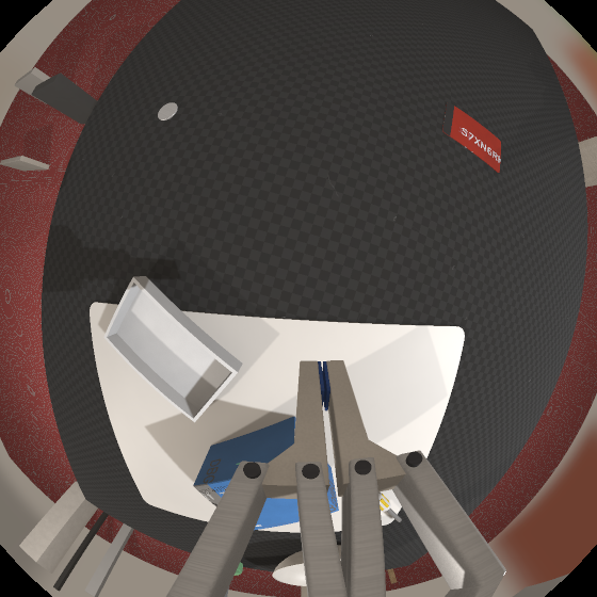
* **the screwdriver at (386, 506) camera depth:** 21.1 cm
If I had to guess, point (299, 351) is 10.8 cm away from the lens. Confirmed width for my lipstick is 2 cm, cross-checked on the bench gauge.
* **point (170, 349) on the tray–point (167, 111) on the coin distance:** 23.8 cm
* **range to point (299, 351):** 19.8 cm
